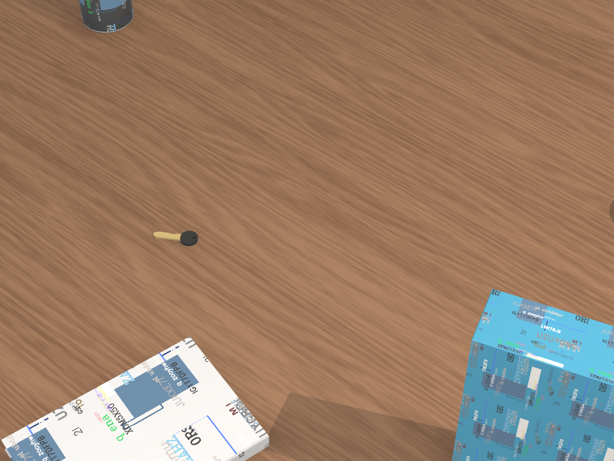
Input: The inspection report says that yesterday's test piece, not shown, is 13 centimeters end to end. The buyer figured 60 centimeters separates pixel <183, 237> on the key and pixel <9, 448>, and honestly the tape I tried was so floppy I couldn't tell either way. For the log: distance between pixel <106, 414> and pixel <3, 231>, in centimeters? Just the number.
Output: 29
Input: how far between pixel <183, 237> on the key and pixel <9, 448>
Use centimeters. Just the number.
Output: 31
